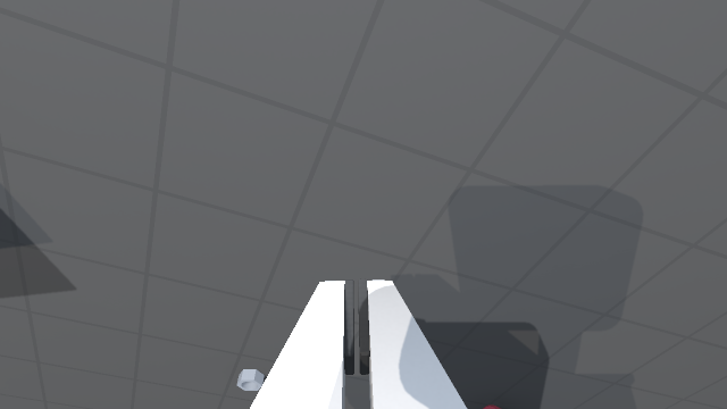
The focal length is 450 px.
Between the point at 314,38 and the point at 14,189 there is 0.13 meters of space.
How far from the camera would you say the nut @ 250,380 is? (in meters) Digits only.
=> 0.25
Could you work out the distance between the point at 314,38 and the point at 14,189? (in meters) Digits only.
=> 0.13
